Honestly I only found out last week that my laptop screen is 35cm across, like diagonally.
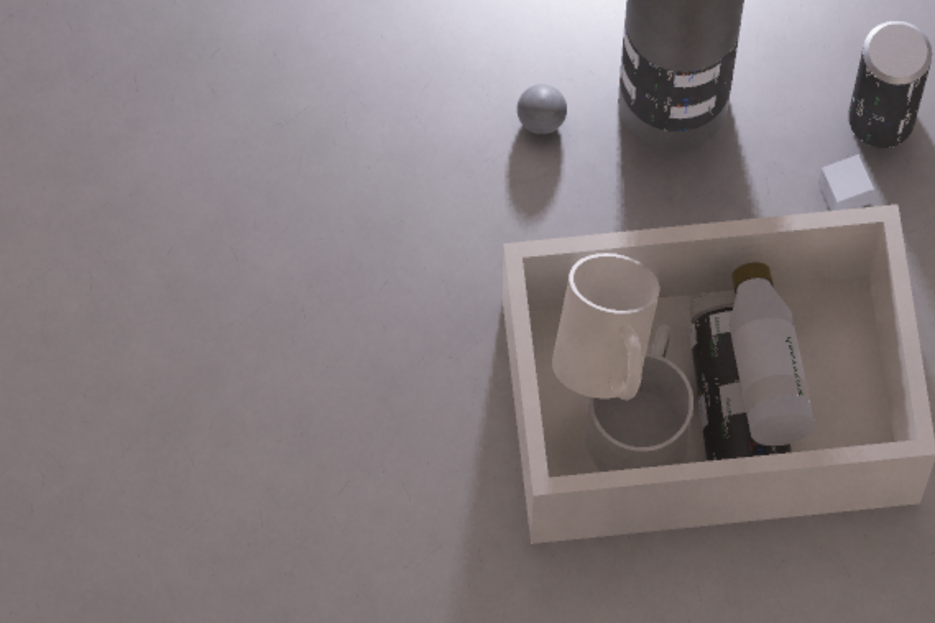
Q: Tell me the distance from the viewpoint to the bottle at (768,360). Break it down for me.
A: Physical size ~ 14.5 cm
Opposite edges: (748, 263), (785, 443)
Size in pixels = sqrt((785 - 748)**2 + (443 - 263)**2) = 184 px
Focal length ~ 3990 px
Distance = focal length * physical size / size in pixels = 3990 * 14.5 / 184 = 314.4 cm
